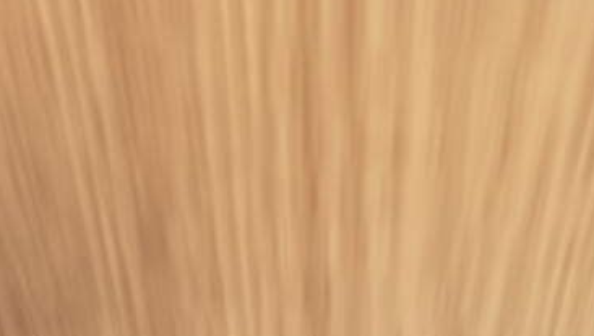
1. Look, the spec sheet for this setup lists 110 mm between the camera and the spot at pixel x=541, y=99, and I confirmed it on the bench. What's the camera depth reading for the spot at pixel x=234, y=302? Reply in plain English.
The camera sees the spot at pixel x=234, y=302 at a depth of 134 mm.
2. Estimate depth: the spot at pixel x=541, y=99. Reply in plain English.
Seen from the camera, the spot at pixel x=541, y=99 lies at a depth of 110 mm.
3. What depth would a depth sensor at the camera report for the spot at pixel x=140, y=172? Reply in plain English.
The z-distance from the camera to the spot at pixel x=140, y=172 is 122 mm.
